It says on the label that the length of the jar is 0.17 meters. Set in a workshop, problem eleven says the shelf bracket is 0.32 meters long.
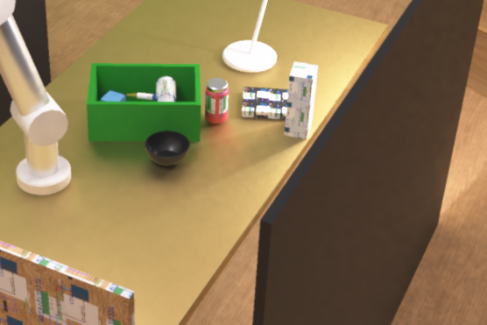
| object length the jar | 0.17 meters |
